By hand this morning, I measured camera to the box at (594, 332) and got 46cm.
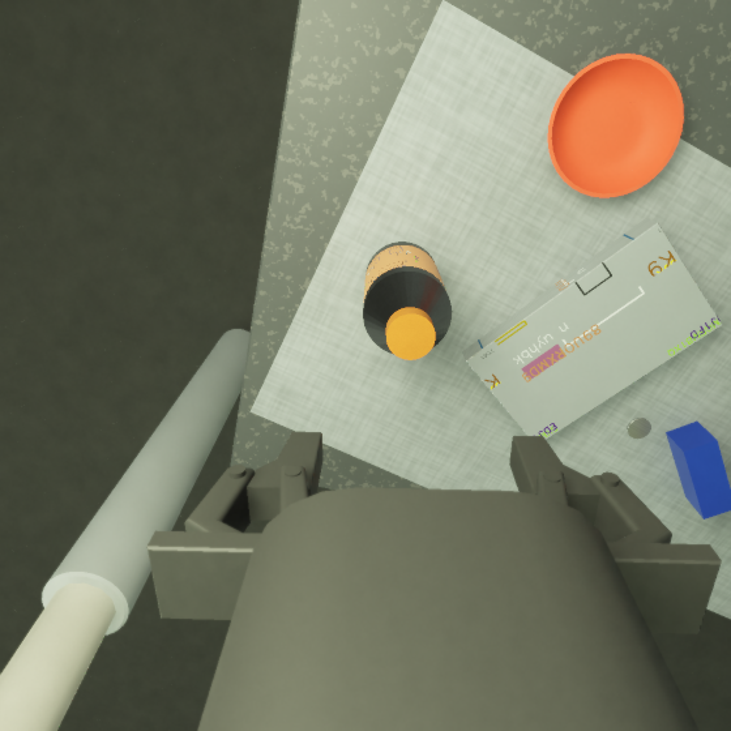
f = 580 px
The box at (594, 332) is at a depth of 46cm.
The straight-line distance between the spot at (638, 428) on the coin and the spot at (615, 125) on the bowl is 26cm.
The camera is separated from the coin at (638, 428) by 52cm.
